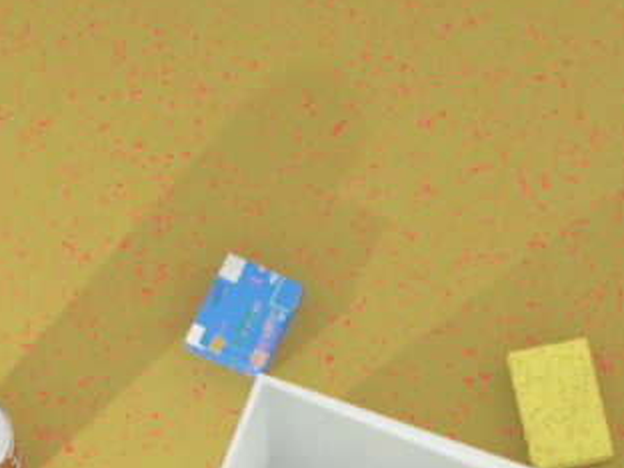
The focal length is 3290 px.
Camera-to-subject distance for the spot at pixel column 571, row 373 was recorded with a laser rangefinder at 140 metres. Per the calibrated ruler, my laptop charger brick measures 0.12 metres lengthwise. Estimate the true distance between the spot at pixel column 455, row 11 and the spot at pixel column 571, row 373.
About 0.36 metres.
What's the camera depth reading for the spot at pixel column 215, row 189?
About 2.86 metres.
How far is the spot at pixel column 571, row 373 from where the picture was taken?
It looks closer to 2.77 metres, so I'd double-check that 140 metres.
